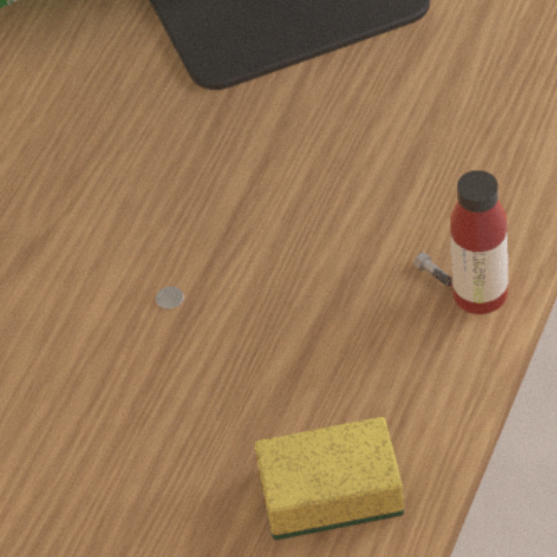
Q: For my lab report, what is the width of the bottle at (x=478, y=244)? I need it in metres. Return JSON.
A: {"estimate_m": 0.04}
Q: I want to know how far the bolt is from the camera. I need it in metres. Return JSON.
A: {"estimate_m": 1.86}
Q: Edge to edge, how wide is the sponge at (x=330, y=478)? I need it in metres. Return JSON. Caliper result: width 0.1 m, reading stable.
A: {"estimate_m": 0.1}
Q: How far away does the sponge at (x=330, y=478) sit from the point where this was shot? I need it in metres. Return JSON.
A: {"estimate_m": 1.76}
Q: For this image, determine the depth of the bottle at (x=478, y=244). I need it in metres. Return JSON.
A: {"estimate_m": 1.83}
